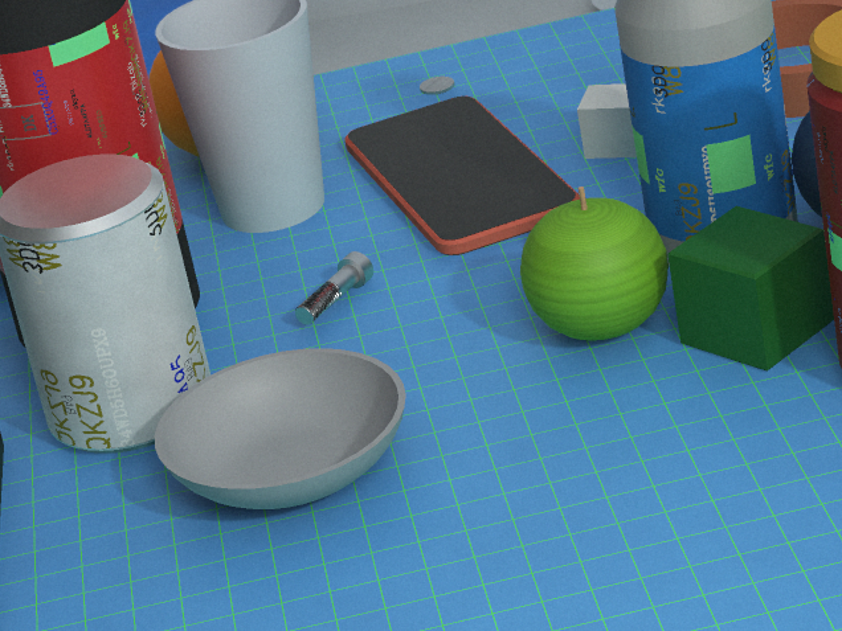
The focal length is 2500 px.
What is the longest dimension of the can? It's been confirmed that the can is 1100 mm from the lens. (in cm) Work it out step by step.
Depth = 110.0 cm (as stated)
Endpoints: (67, 161), (138, 447)
Size in the image = √((138 - 67)² + (447 - 161)²) = 295 px
Real size = depth · size in the image / focal length = 110.0 · 295 / 2500 = 13.0 cm
